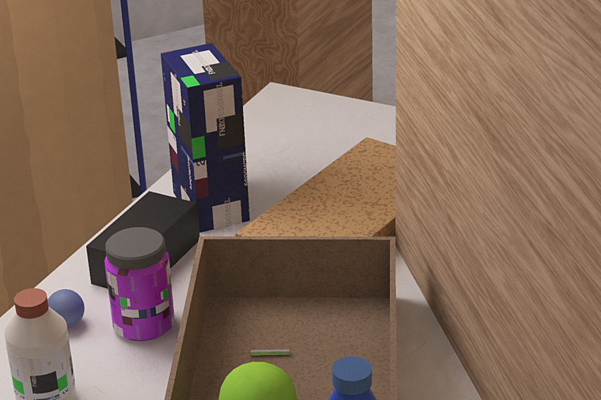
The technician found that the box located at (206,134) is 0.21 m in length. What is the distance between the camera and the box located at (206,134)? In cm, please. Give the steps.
Physical size = 21.0 cm (given)
Edges: (199, 45), (215, 229)
Size in pixels = √((215 − 199)² + (229 − 45)²) = 185 px
Focal length ≈ 1380 px
Distance = focal length × physical size / size in pixels = 1380 × 21.0 / 185 = 156.6 cm
